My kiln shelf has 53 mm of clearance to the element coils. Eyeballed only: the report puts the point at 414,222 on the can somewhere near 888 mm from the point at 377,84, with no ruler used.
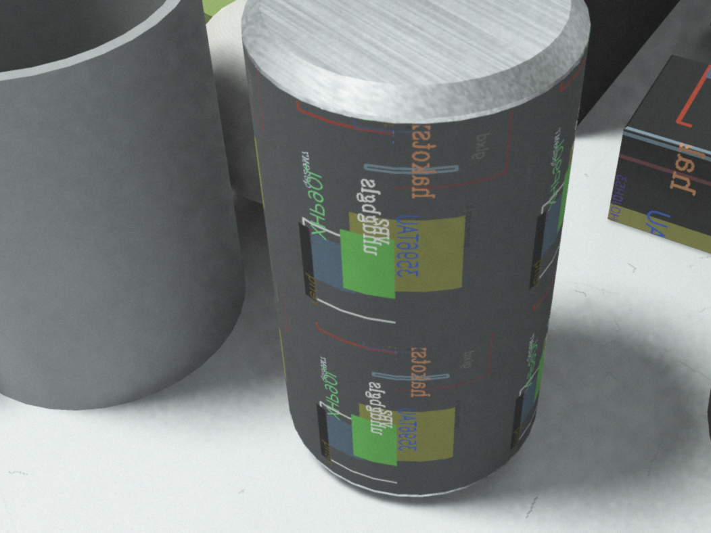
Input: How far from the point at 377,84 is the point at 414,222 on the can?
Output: 28 mm
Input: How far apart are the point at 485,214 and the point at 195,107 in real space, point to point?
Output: 87 mm
